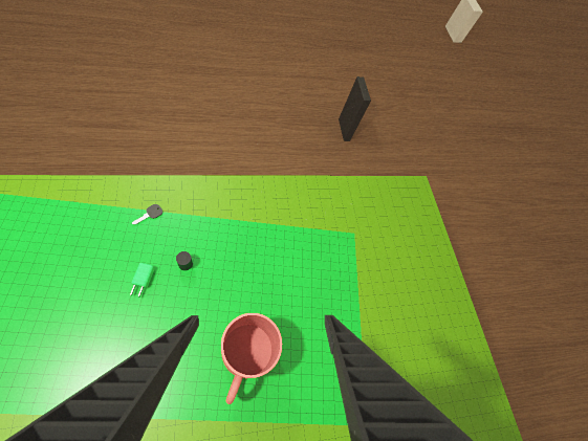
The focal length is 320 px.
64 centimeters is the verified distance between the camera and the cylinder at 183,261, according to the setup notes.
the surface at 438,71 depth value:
283 centimeters
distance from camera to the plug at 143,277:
62 centimeters
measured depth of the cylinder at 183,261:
64 centimeters
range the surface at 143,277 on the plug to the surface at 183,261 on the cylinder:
9 centimeters
